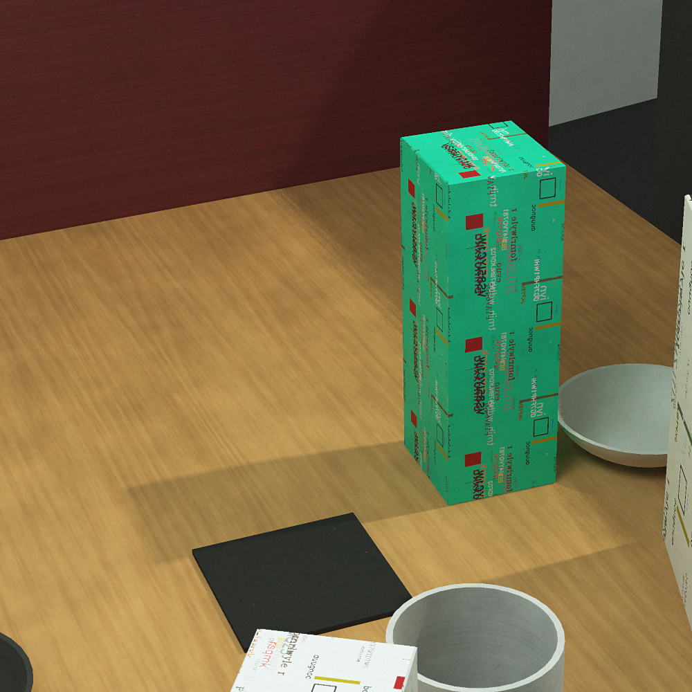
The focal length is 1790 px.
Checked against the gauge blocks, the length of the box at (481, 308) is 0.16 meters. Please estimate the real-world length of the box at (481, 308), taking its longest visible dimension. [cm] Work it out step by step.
Actual size = 16.0 cm, as given
There's nothing to calculate: the length is 16.0 cm.
